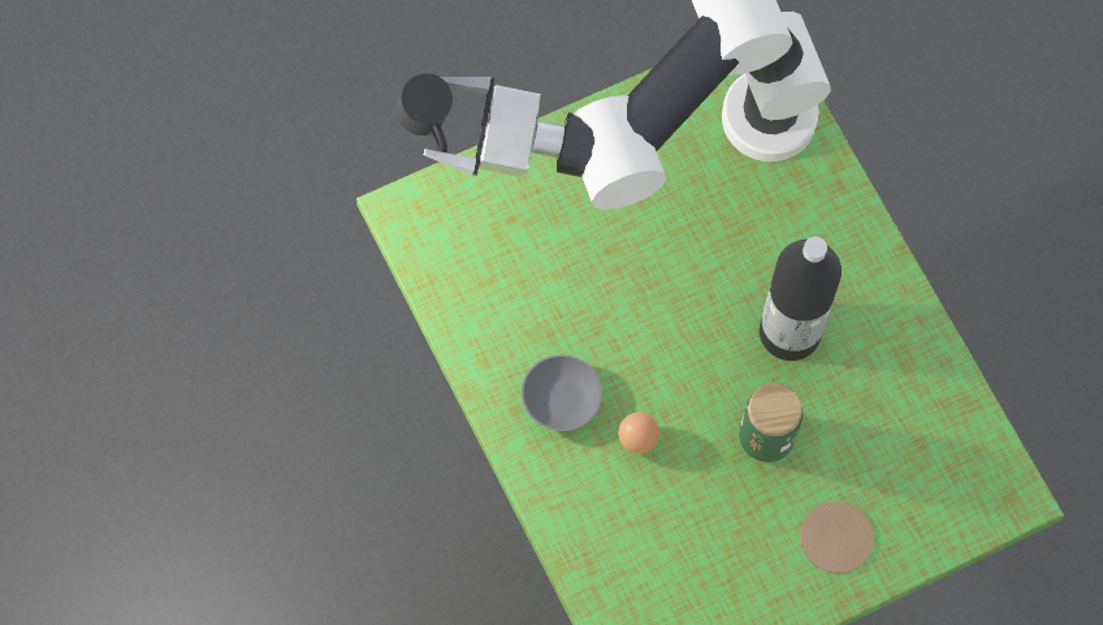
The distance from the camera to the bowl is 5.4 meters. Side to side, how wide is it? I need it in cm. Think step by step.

Distance from the camera = 540.0 cm (from the question)
Opposite edges: (522, 392), (601, 392)
Span in pixels = 601 − 522 = 79 px
Focal length ≈ 2980 px
Actual span = distance from the camera × span in pixels ÷ focal length = 540.0 × 79 ÷ 2980 = 14.3 cm
